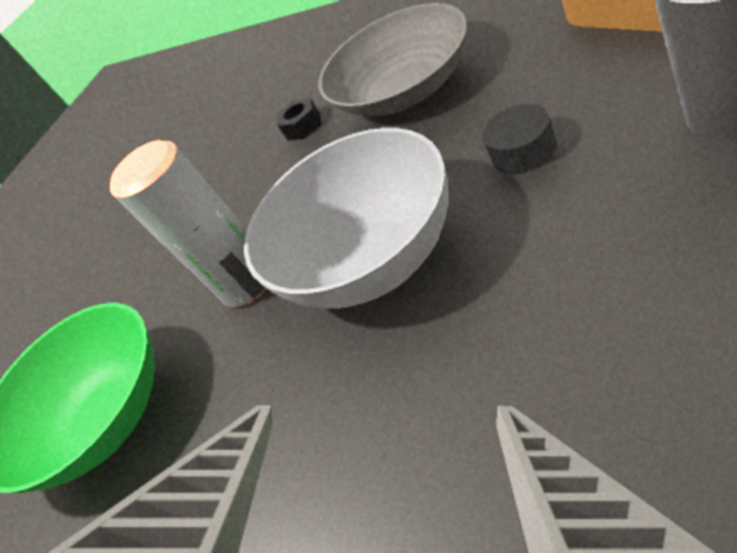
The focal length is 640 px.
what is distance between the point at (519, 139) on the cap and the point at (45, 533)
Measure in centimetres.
Around 43.1 cm, point to point.
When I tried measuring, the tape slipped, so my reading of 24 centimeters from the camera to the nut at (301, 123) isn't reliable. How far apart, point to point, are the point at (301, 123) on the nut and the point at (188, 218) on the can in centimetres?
Just about 21.7 cm.
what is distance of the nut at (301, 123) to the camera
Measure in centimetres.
62 cm, roughly.
